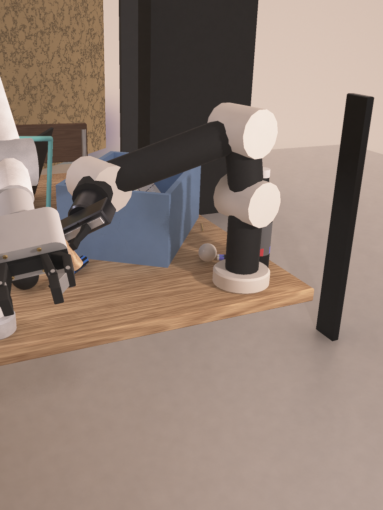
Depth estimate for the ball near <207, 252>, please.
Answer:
About 1.33 metres from the camera.
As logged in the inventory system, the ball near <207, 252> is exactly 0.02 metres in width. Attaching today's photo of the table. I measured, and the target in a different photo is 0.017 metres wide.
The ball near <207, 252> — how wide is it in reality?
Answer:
0.02 metres
